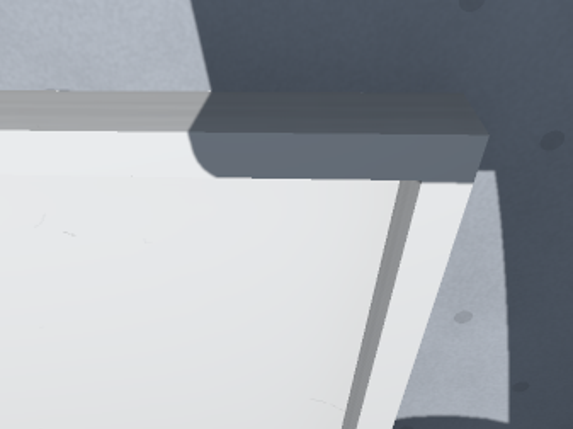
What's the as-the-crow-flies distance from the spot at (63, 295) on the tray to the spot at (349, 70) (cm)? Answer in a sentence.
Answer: The distance from the spot at (63, 295) on the tray to the spot at (349, 70) is 6.1 cm.
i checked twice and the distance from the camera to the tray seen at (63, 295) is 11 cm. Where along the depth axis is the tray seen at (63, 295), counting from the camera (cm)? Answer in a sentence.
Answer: The tray seen at (63, 295) is at a depth of 11 cm.
